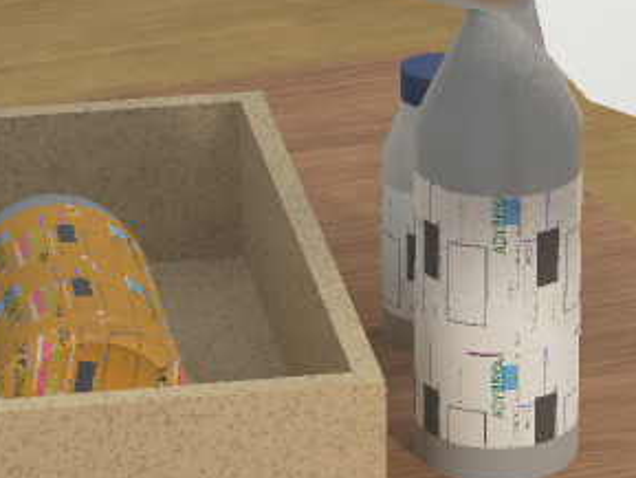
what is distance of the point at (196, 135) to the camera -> 1.89 m
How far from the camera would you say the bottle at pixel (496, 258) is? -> 1.68 m
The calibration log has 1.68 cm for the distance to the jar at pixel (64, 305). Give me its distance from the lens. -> About 1.68 m, going by the photo. Is 1.68 cm a typo?
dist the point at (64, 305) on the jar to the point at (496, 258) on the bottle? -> 0.16 m
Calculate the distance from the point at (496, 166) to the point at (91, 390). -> 0.17 m
